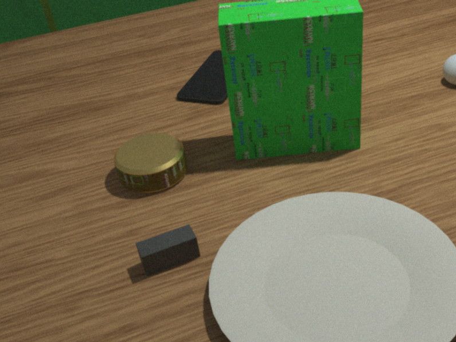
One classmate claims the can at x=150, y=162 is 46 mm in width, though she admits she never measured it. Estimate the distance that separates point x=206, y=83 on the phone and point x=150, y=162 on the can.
240 mm
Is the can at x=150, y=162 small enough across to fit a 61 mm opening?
no
